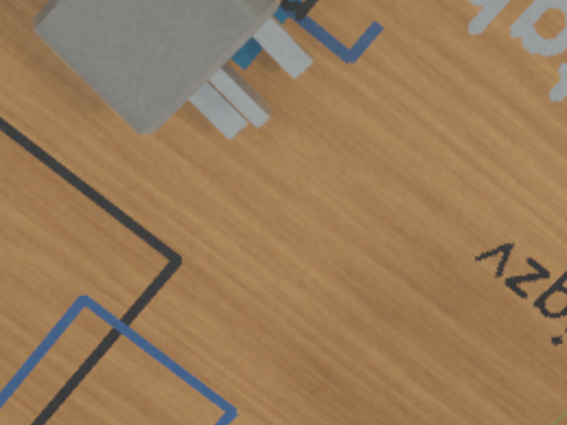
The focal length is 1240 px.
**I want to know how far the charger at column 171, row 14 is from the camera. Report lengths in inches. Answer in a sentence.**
It's roughly 10.6 in from the lens.

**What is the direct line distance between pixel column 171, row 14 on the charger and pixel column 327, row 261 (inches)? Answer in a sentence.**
I get 3.5 in.

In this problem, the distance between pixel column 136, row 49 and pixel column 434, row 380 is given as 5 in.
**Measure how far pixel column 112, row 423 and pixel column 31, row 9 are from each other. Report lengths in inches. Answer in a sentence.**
I get 4.7 in.

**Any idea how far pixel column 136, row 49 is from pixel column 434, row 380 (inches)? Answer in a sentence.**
That's given as 5 in.

